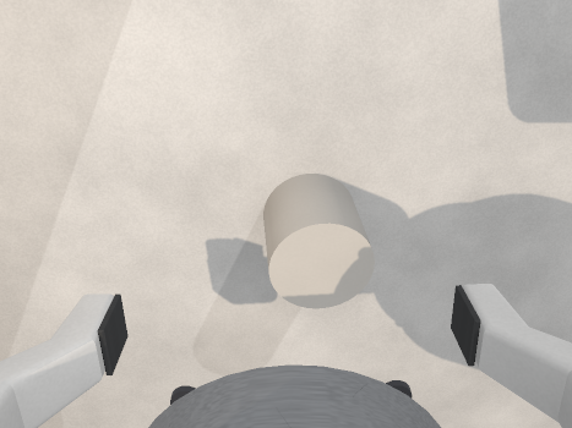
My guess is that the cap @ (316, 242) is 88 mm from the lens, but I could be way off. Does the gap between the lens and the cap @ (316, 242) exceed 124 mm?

Yes

